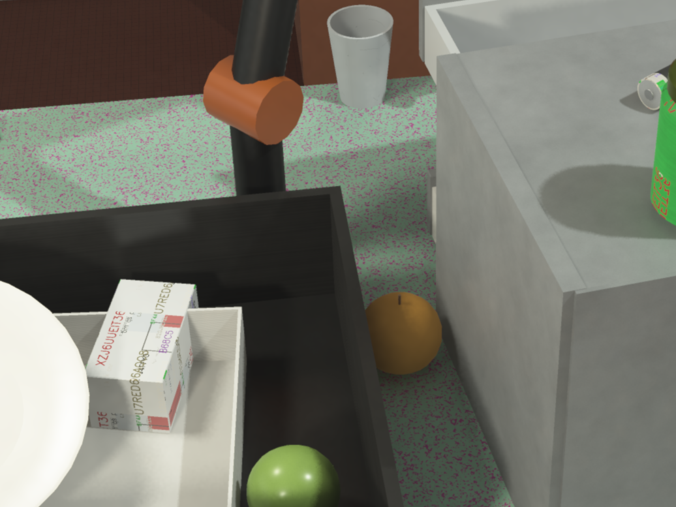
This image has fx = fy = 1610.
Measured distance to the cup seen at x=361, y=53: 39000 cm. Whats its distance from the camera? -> 39000 cm can't be right. It looks like about 170 cm.
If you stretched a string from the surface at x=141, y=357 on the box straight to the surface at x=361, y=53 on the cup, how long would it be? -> 49.4 cm
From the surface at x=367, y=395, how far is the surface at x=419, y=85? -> 62.4 cm
